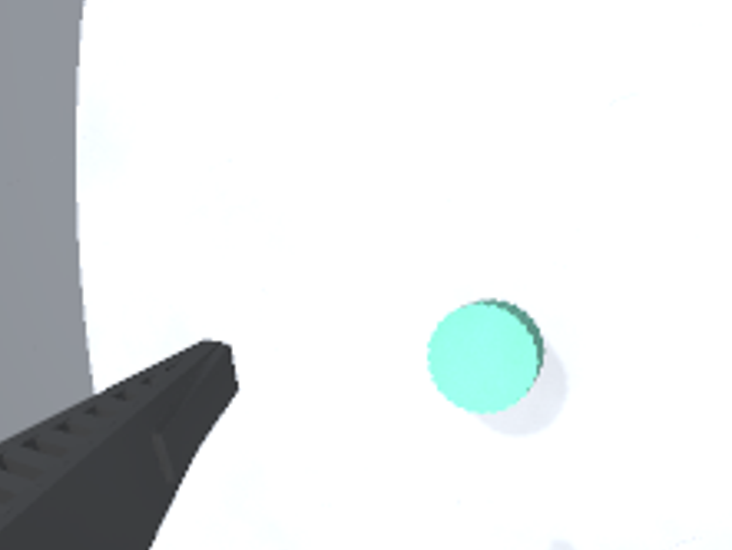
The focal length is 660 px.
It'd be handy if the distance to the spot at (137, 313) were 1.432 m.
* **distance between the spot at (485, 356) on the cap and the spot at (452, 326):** 0.015 m
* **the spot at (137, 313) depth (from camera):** 0.295 m
